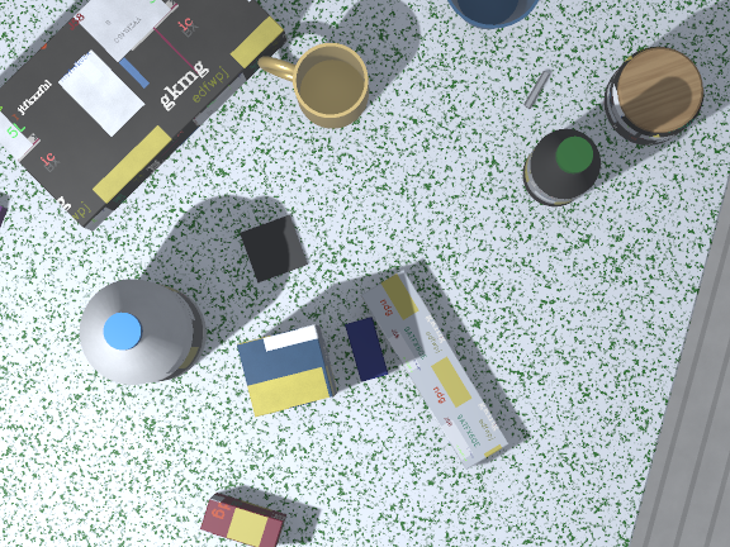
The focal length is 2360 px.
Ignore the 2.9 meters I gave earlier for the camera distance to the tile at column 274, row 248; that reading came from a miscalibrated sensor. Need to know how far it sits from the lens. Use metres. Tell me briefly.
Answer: The depth is 2.2 meters.
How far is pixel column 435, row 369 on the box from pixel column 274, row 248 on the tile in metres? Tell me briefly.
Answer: Estimated: 0.2 meters.
